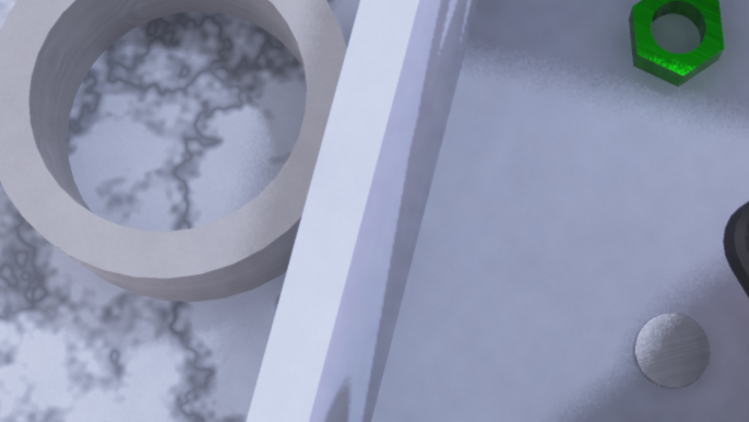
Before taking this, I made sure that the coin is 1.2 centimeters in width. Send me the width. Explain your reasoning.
Physical size ≈ 1.2 cm, as given
No estimate is needed, so the answer is 1.2 cm.
